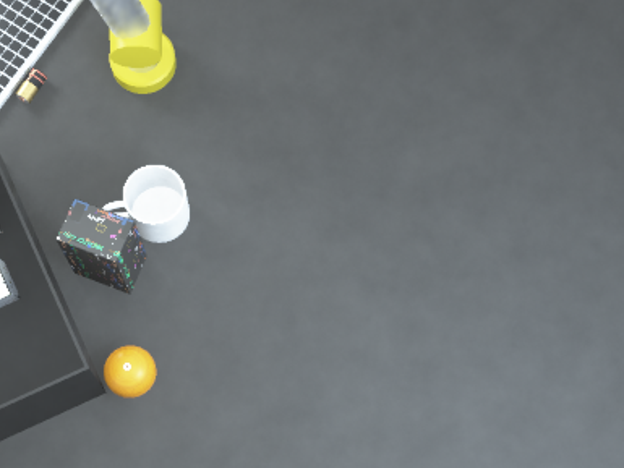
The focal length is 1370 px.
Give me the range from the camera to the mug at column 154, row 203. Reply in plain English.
The camera sees the mug at column 154, row 203 at a depth of 2.1 meters.
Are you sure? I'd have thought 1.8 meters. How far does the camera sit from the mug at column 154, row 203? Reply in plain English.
The scene depth at the mug at column 154, row 203 is 2.1 meters.
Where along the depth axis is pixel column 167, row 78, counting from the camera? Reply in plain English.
The camera is separated from pixel column 167, row 78 by 2.1 meters.
